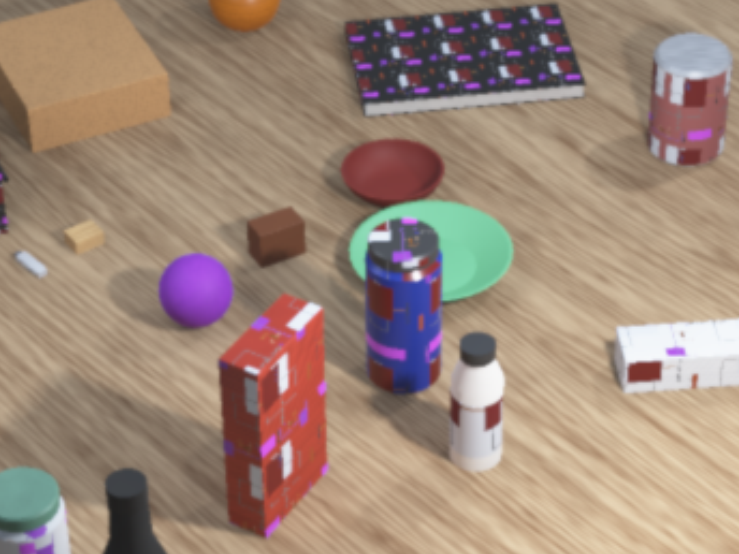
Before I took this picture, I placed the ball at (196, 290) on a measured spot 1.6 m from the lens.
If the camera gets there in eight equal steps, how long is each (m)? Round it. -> 0.2 m
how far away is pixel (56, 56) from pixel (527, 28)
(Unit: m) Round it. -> 0.4 m
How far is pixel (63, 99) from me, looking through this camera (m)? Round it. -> 1.8 m
